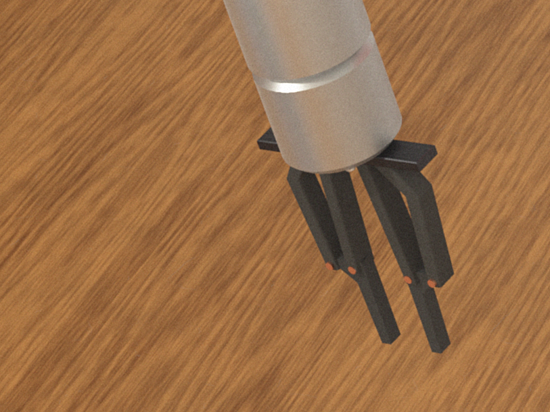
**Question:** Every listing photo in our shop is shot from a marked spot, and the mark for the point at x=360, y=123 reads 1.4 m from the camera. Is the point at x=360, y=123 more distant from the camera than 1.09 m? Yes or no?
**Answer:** Yes.

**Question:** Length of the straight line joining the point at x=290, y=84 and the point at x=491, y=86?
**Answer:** About 1.53 m.

